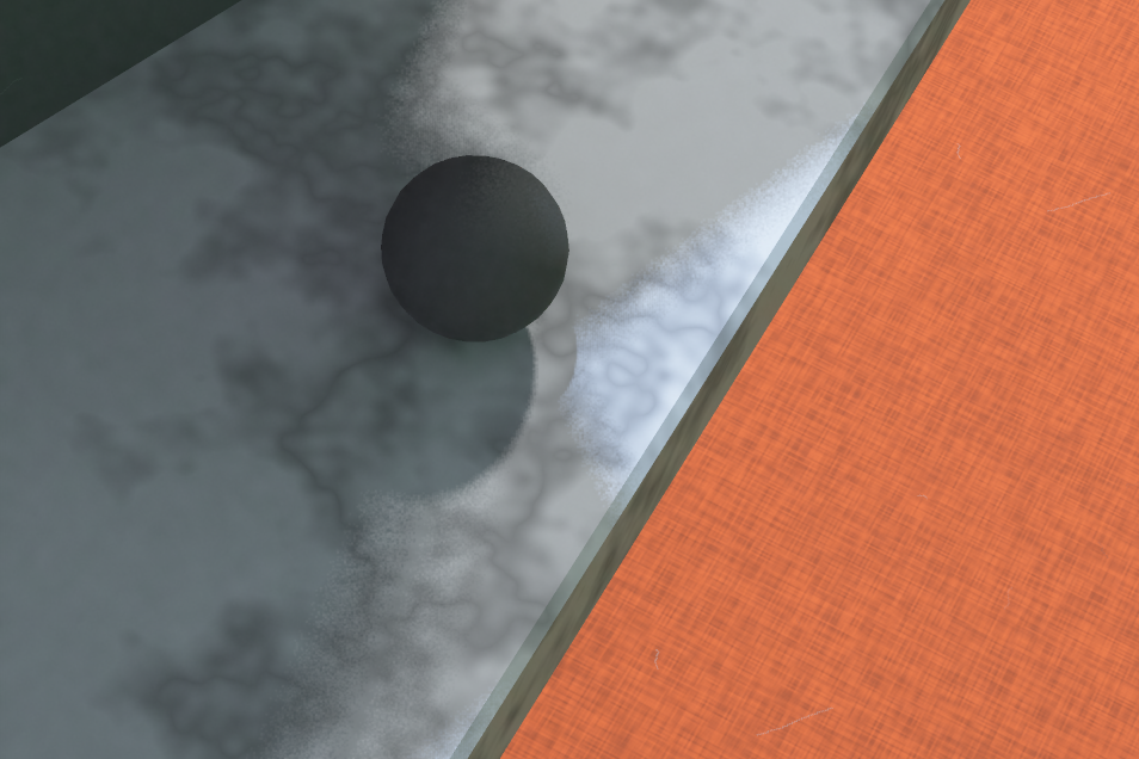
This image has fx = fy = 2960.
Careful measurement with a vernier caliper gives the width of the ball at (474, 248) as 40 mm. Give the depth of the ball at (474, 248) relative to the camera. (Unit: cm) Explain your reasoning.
Physical span: about 4.0 cm (given)
Edge pixels: (398, 299), (552, 196)
Span in the image = sqrt((552 - 398)^2 + (299 - 196)^2) = 185 px
Distance = focal length * physical span / span in the image = 2960 * 4.0 / 185 = 64.0 cm
